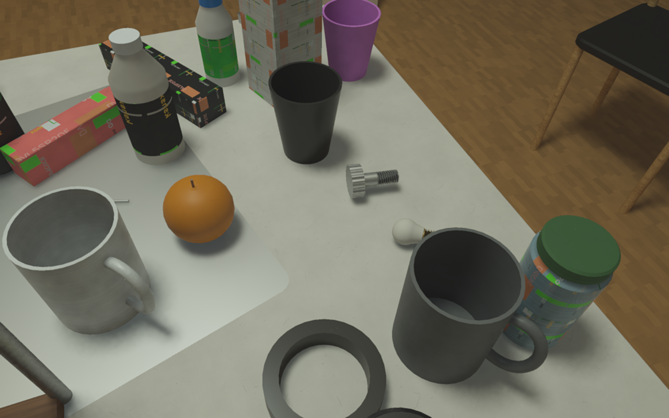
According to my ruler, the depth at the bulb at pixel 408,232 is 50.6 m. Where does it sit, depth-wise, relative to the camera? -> 50.6 m can't be right. It looks like about 50.6 centimeters.
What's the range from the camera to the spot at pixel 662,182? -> 175.3 centimeters.
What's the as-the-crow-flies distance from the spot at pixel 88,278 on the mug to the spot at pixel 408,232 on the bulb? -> 29.9 centimeters.
